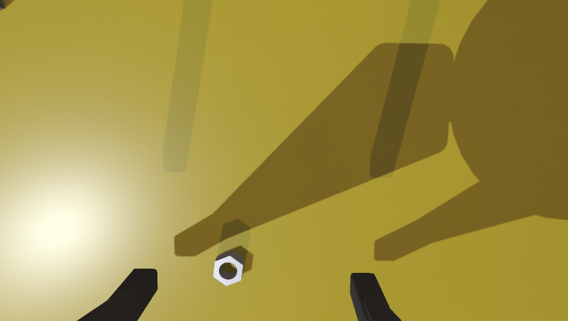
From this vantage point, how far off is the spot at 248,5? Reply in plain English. About 0.141 m.
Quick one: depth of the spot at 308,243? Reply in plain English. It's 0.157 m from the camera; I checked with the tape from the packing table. That's given as 0.157 m.
